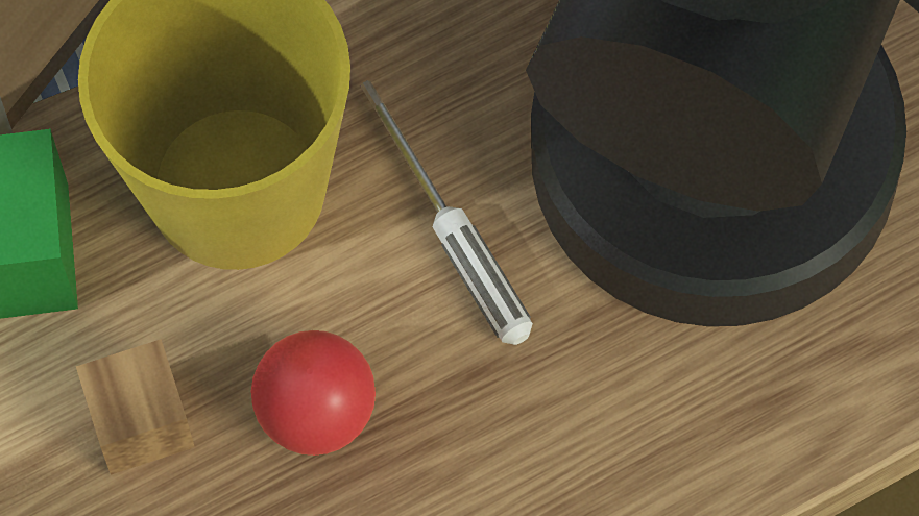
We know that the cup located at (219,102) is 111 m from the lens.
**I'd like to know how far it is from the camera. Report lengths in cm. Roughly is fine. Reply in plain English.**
111 m can't be right. It looks like about 111 centimeters.

